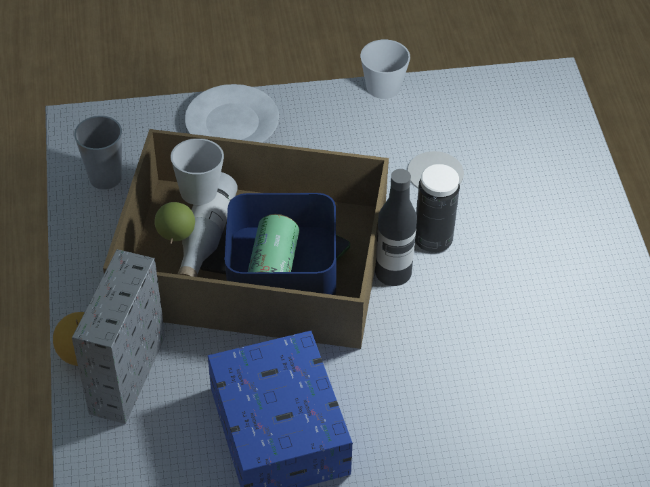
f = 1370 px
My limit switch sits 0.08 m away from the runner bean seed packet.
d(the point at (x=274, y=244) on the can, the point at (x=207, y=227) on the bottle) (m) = 0.12
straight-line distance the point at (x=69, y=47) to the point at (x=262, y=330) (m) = 1.97
